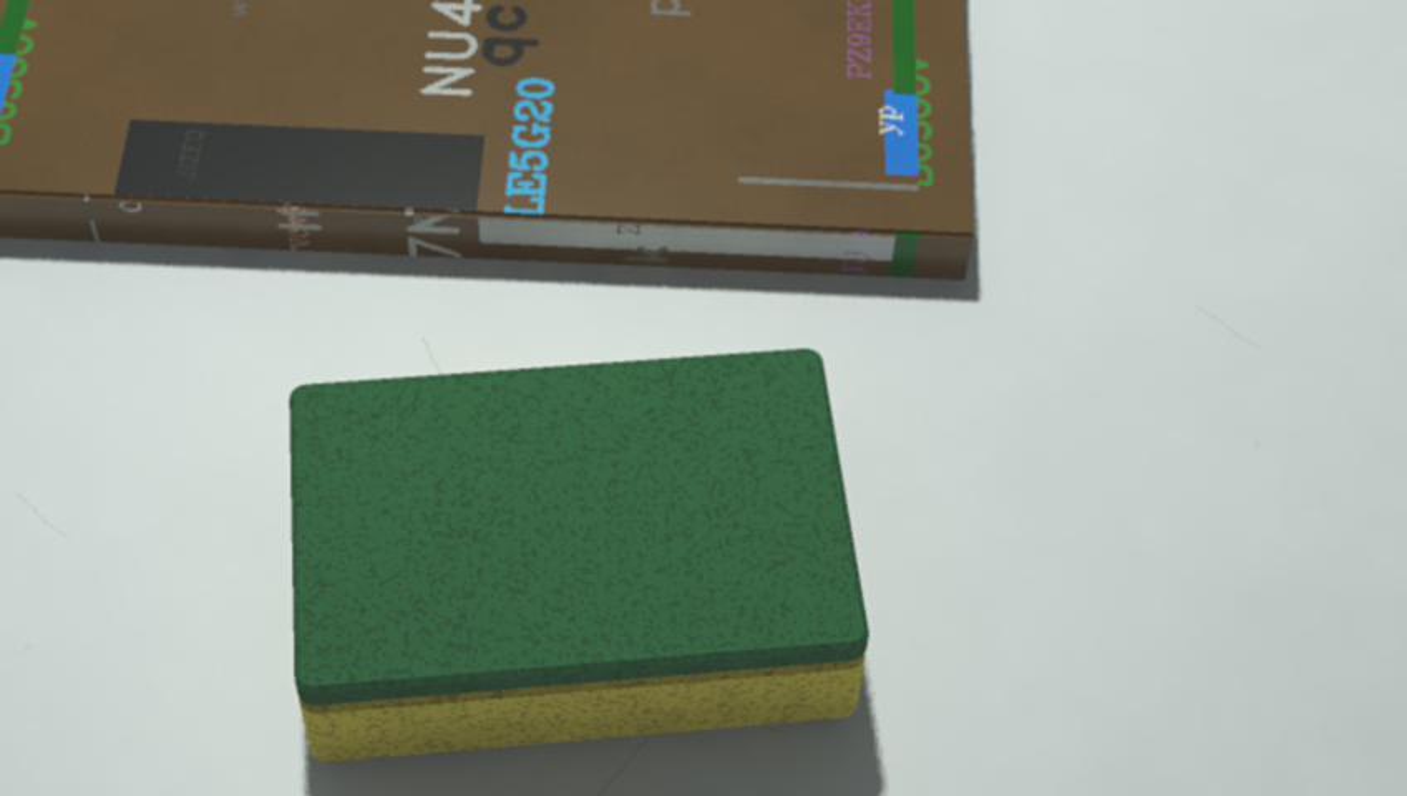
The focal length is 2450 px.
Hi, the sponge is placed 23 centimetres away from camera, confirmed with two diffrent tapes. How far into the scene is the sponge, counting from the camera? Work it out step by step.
Distance = 23.0 cm (your figure)
There's nothing to calculate: the depth is 23.0 cm.
